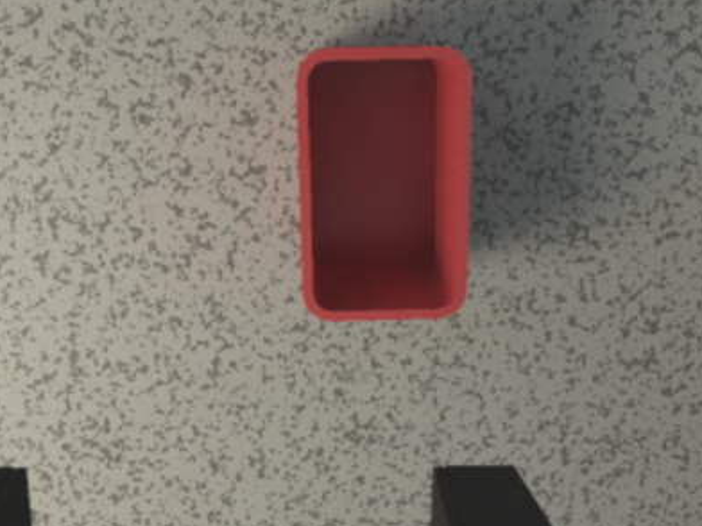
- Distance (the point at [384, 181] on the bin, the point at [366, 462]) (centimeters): 13
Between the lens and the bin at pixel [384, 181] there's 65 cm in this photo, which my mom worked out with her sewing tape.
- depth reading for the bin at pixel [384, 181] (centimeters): 65
